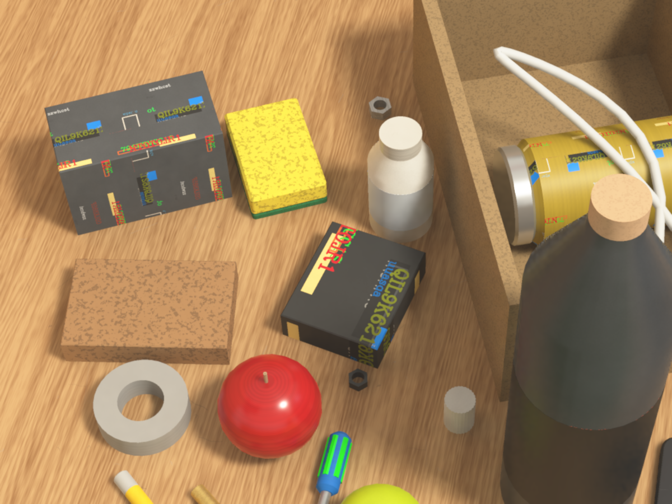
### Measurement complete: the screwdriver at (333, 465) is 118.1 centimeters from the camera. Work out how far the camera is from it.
118.1 centimeters

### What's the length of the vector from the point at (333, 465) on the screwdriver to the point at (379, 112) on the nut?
37.1 centimeters

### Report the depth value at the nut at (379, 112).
140.1 centimeters

